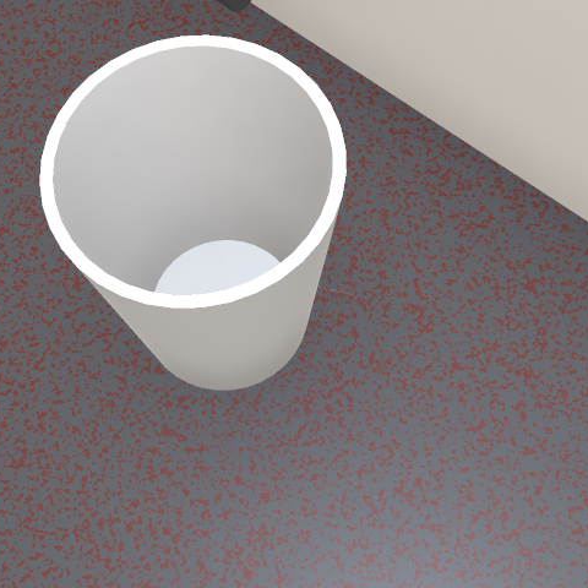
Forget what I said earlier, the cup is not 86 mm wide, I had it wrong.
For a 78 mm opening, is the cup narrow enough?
Yep.
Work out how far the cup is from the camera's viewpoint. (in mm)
Around 337 mm.
